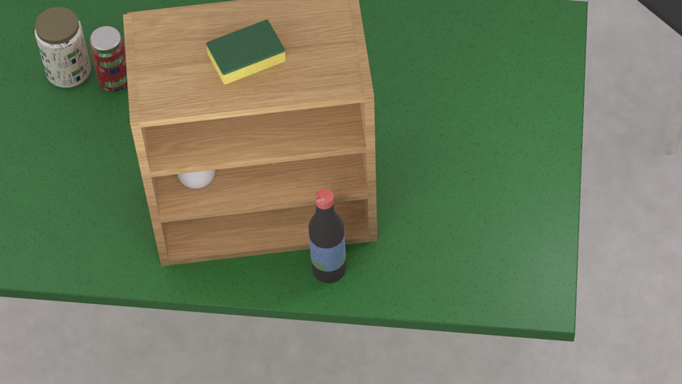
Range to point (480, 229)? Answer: I'd estimate 3.17 m.
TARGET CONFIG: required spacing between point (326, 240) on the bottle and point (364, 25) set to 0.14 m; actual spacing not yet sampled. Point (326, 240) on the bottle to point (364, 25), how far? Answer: Just about 0.59 m.
